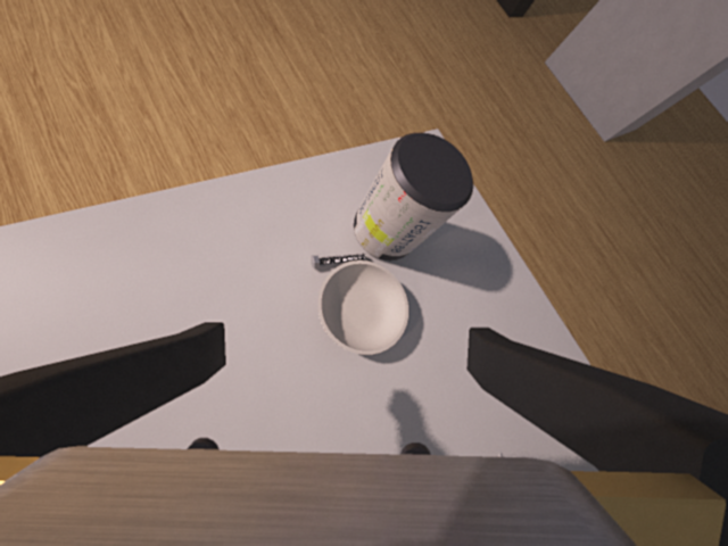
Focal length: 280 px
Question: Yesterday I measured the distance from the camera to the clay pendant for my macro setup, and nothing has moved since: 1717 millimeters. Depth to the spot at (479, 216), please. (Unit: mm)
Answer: 373 millimeters

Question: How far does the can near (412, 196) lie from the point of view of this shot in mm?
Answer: 206 millimeters

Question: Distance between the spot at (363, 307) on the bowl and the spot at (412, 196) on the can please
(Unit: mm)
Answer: 119 millimeters

